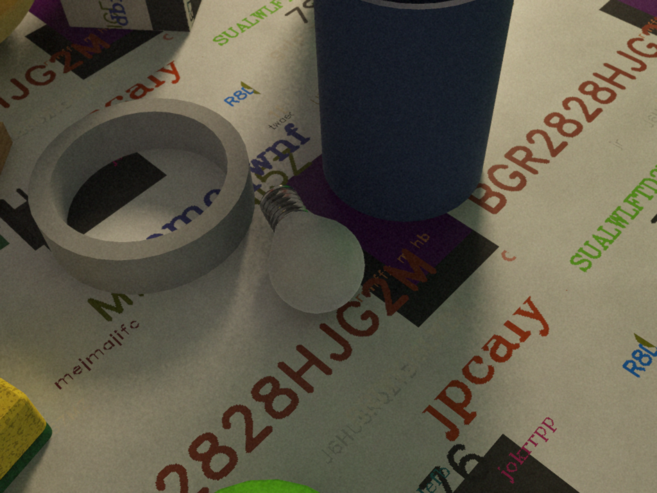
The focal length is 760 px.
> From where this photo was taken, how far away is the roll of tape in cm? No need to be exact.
I'd estimate 36 centimeters.
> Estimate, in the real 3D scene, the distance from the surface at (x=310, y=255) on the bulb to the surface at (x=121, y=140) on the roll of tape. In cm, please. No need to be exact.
My estimate is 13 centimeters.
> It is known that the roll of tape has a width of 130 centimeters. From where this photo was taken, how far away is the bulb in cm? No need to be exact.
It's 28 centimeters away.
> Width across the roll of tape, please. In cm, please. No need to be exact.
I think there's been a mix-up: it looks like 9 centimeters, not 130 centimeters.
